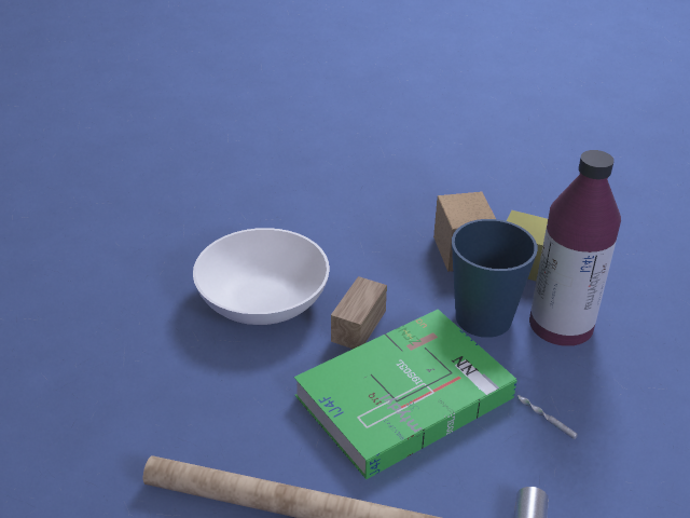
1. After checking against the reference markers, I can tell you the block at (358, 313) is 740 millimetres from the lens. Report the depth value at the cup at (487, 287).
about 719 millimetres
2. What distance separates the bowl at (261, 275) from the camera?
about 818 millimetres
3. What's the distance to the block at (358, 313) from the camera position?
740 millimetres
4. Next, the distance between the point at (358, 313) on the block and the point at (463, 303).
about 88 millimetres
